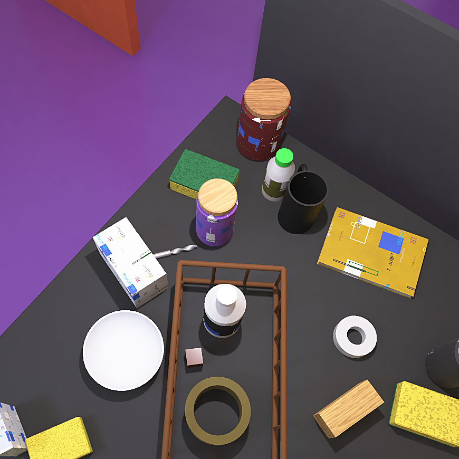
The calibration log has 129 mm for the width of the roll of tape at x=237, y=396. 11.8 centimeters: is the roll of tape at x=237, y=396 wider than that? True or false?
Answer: true
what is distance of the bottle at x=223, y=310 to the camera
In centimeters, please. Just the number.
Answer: 97.7
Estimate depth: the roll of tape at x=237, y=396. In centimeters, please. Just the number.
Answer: 101.1
